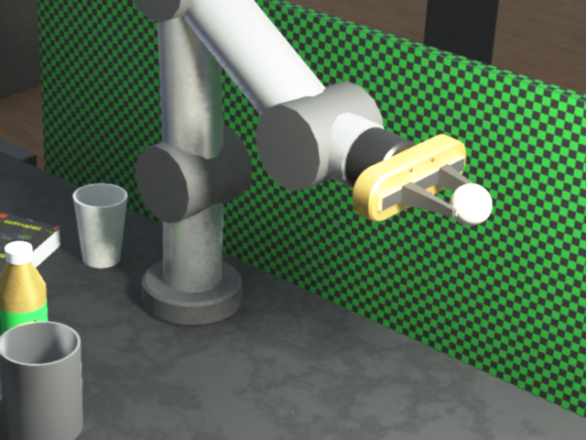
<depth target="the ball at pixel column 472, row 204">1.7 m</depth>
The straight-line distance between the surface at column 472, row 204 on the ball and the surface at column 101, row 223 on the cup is 0.8 m.
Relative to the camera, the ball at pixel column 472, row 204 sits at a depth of 1.7 m.
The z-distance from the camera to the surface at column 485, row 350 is 2.3 m.
